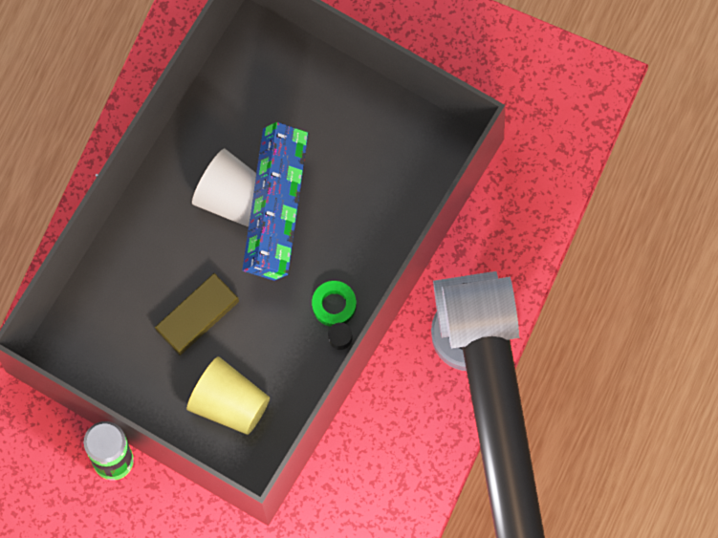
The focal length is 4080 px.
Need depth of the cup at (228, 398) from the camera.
Around 5.23 meters
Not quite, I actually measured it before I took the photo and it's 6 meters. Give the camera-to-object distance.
6 meters
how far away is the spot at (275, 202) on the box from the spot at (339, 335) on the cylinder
Around 0.23 meters
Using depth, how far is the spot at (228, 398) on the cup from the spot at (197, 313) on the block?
Around 0.16 meters
